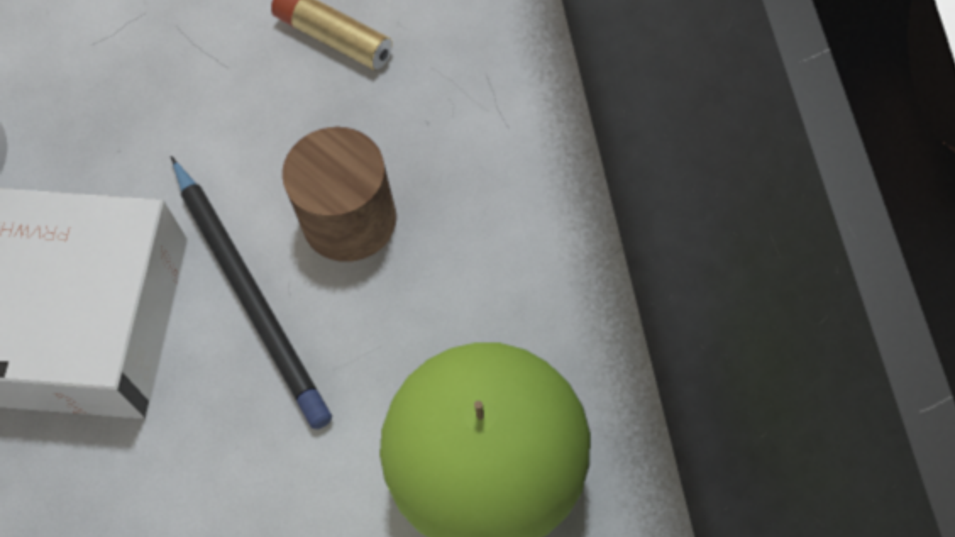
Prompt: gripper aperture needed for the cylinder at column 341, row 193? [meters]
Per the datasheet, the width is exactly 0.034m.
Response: 0.034m.

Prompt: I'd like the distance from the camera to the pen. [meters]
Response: 0.417m.

